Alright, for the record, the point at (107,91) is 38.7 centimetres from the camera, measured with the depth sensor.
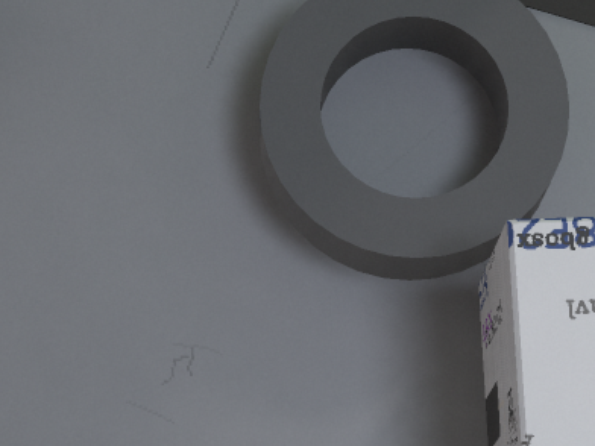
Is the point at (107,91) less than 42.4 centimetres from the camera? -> Yes.
